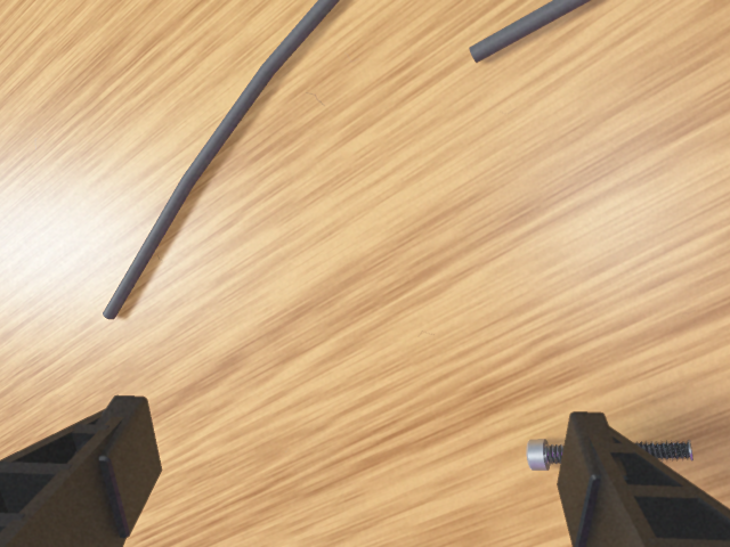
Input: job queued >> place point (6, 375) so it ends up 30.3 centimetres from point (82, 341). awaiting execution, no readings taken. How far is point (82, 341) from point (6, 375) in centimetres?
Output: 4.5
